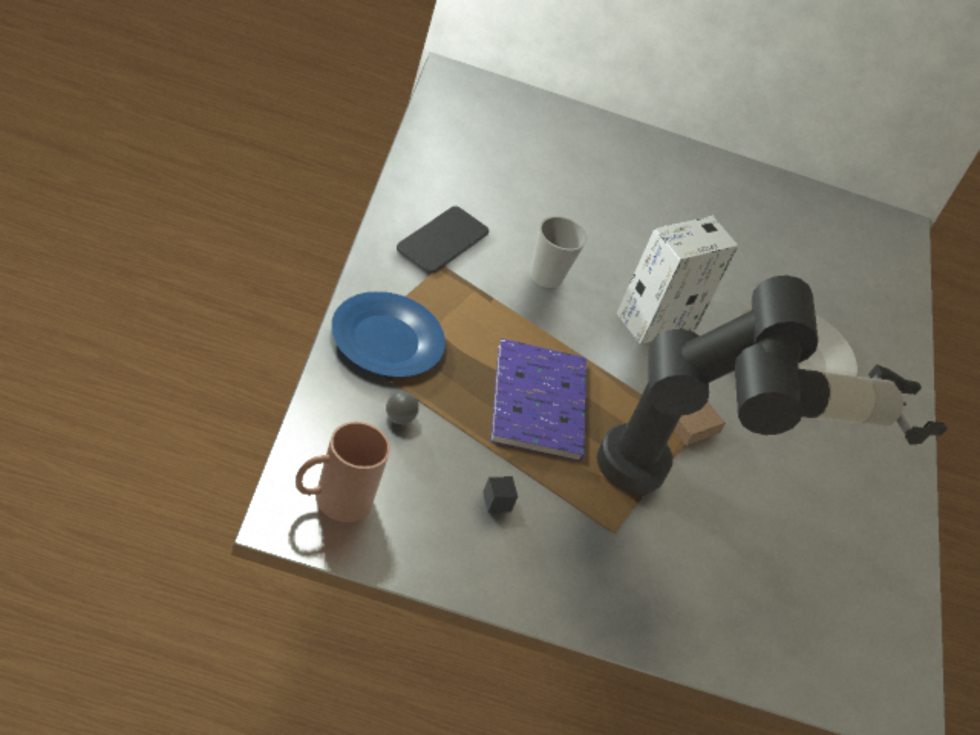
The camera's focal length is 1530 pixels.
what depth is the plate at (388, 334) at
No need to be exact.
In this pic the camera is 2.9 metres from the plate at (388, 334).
2.9 metres

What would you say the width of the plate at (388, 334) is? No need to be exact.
0.2 metres

